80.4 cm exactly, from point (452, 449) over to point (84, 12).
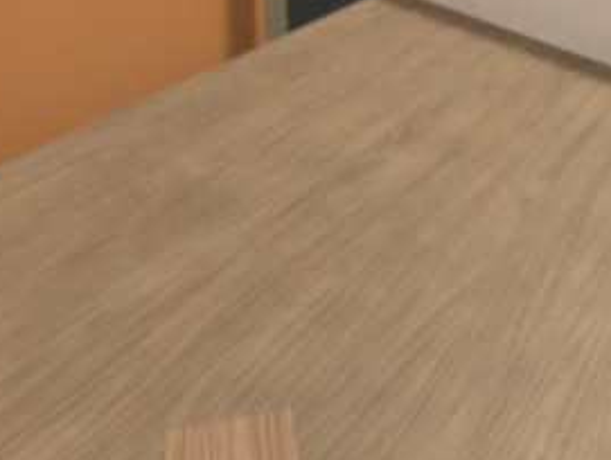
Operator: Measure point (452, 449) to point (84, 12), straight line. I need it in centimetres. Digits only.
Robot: 80.4
